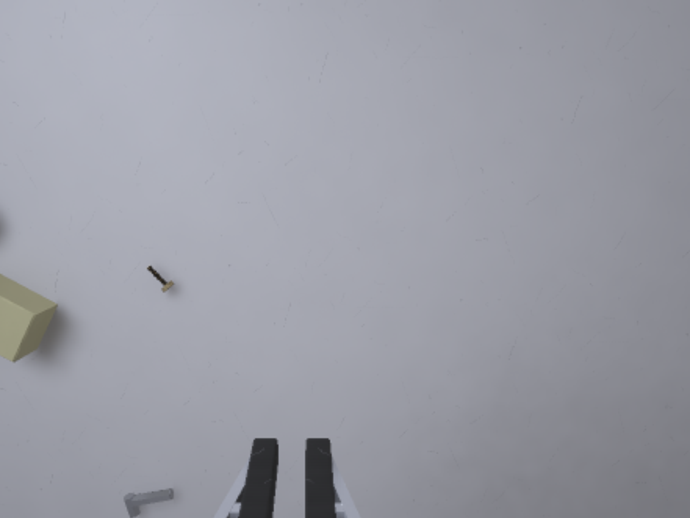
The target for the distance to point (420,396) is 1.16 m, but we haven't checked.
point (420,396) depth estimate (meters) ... 0.359
